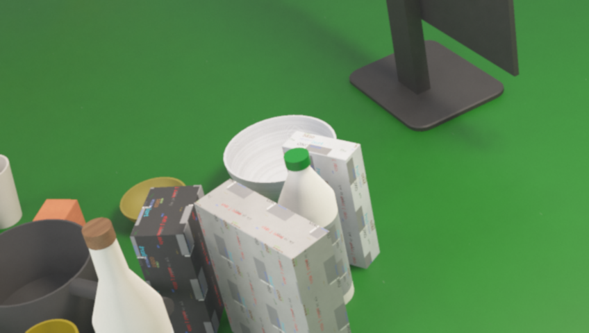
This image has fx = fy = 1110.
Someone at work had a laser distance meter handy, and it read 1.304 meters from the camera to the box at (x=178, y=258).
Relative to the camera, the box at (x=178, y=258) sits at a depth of 1.304 meters.
